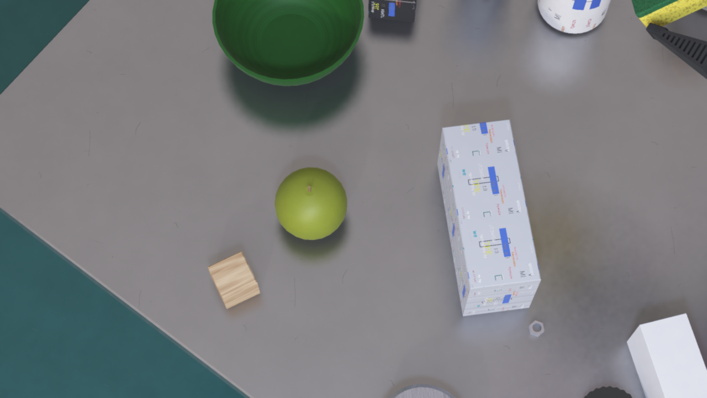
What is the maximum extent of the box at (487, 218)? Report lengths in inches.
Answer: 7.1 in.
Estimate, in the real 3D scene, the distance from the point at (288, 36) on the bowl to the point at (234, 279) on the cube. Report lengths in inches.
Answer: 11.1 in.
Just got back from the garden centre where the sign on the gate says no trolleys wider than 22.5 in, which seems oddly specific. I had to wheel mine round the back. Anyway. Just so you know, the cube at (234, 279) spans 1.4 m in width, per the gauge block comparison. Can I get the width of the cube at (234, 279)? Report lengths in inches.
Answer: About 1.4 in, going by the photo. Is 1.4 m a typo?
